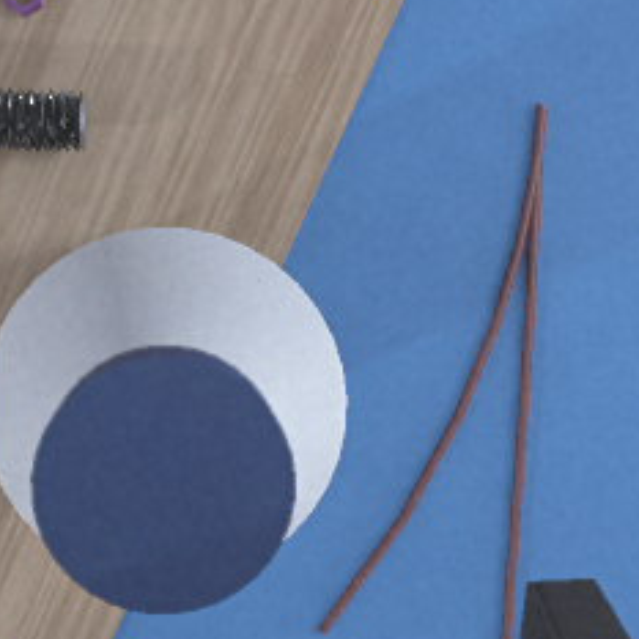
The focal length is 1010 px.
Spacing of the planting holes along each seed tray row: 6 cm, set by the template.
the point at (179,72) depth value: 28 cm
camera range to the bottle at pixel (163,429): 11 cm
